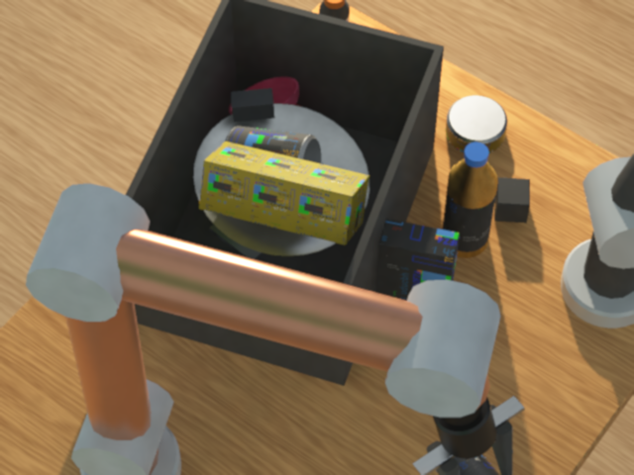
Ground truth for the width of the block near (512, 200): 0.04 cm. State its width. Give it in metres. Roughly 0.04 m. The 0.04 cm figure must have the wrong number or unit.
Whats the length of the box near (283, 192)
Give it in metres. 0.2 m
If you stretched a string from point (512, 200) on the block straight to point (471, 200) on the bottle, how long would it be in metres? 0.13 m
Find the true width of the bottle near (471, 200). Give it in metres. 0.06 m
